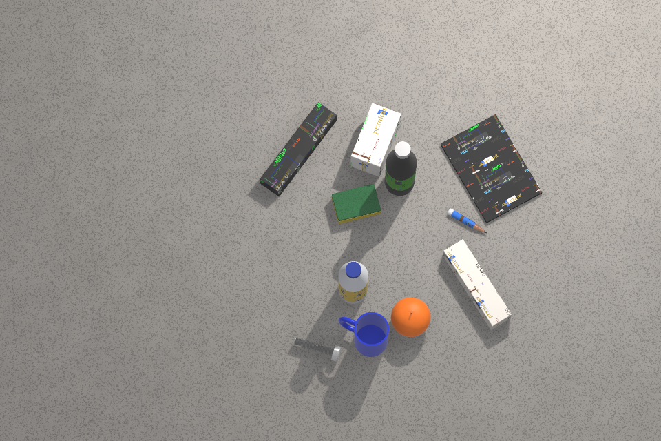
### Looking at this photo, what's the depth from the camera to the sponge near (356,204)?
409 centimetres

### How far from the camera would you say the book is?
413 centimetres

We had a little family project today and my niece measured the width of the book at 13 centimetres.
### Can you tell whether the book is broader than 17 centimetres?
No

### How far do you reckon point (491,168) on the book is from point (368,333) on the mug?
42 centimetres

